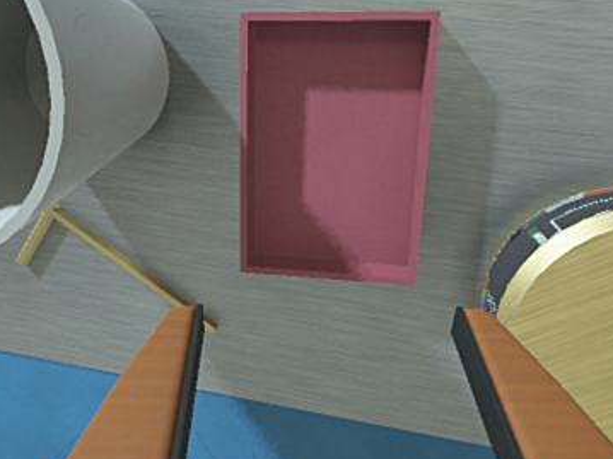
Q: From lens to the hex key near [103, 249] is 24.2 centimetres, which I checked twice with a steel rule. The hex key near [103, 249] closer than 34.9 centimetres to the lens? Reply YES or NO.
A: YES
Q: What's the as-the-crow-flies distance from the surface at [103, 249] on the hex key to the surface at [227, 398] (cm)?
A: 8.4 centimetres
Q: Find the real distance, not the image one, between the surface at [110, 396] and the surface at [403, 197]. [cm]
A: 15.5 centimetres
